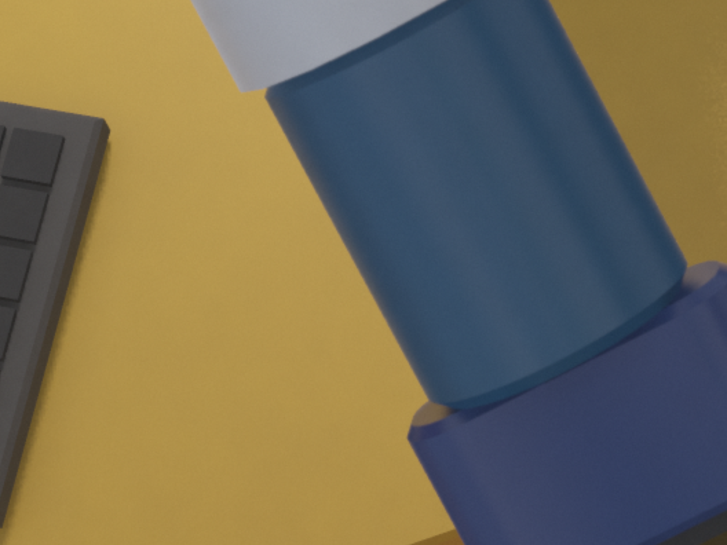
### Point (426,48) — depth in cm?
73.3 cm

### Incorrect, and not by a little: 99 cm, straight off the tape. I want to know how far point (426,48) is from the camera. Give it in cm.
99 cm

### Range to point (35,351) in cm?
166.1 cm

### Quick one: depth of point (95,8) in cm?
173.1 cm

